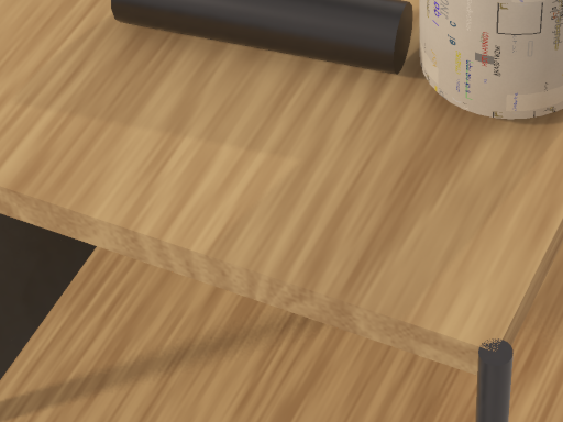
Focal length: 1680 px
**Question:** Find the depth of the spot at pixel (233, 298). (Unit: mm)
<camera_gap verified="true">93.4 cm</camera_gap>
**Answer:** 934 mm.

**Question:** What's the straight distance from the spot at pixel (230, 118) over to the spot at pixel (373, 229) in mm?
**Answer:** 90 mm.

